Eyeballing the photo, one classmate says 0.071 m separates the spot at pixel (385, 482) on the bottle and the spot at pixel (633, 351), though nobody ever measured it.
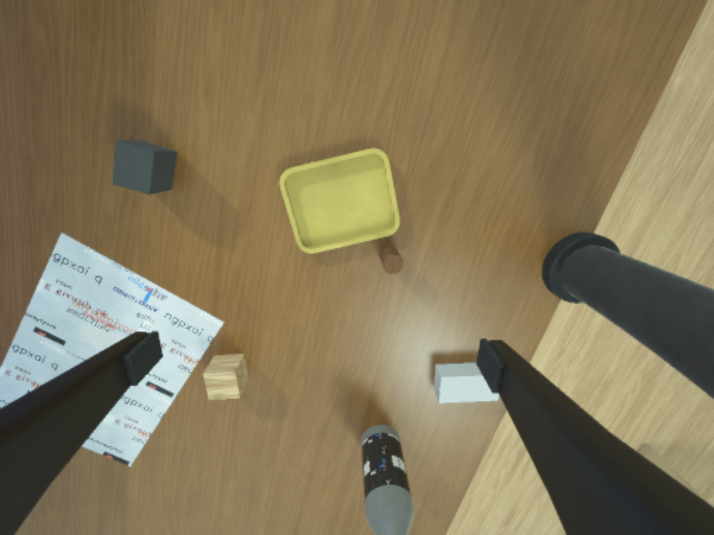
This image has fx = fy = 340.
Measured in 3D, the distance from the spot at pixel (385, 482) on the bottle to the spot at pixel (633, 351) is 1.74 m.
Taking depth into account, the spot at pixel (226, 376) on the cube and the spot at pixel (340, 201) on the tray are 0.259 m apart.
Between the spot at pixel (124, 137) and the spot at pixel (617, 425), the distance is 2.316 m.
